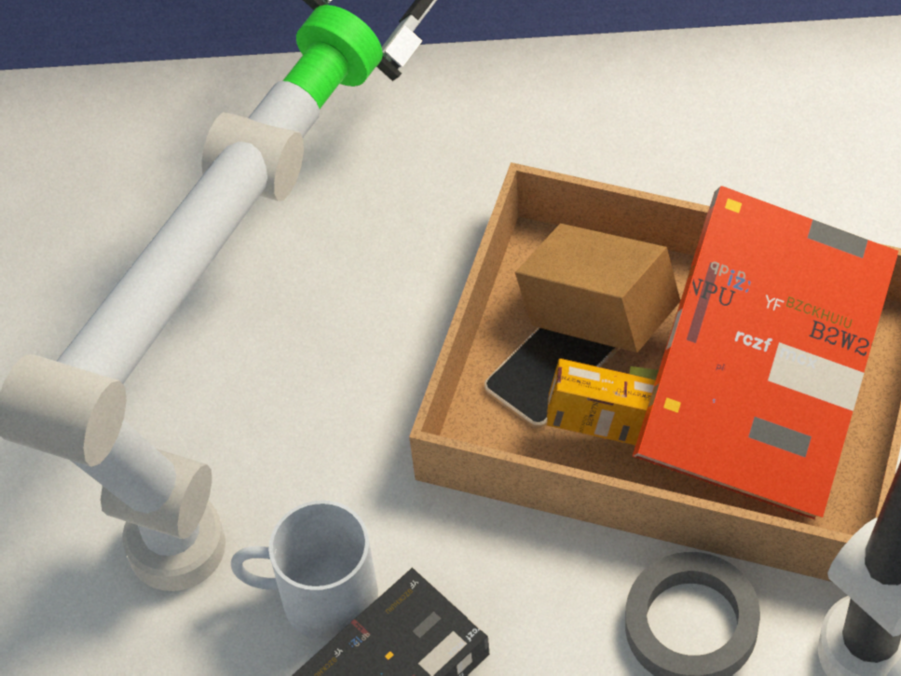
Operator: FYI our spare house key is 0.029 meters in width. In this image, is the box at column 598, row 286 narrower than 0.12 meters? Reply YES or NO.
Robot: YES
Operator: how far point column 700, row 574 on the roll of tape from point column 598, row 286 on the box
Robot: Approximately 0.26 meters.
